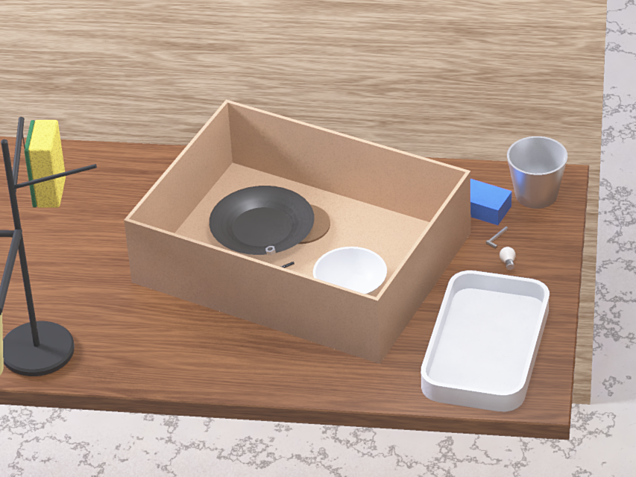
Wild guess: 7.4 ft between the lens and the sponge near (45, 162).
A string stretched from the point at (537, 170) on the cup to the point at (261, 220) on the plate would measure 1.4 ft.
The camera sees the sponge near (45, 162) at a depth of 11.4 ft.
